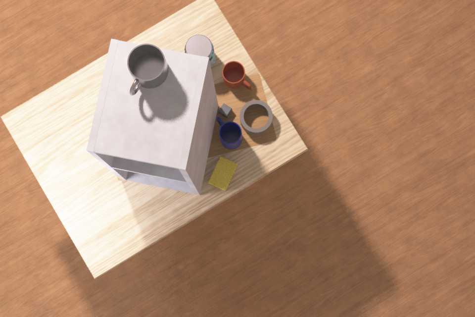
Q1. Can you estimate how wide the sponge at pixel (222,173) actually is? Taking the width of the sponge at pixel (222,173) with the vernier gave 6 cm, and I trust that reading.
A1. 6 cm.

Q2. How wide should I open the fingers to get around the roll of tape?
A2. 10 cm.

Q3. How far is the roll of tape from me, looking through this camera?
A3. 289 cm.

